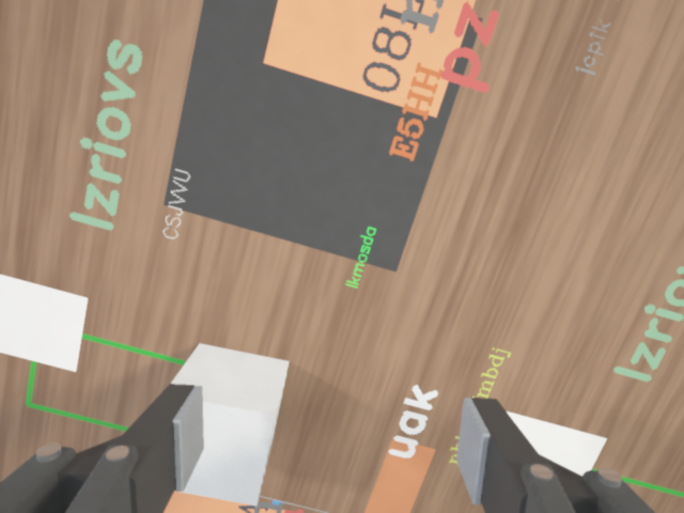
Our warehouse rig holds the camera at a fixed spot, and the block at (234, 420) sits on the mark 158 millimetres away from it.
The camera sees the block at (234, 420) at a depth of 158 millimetres.
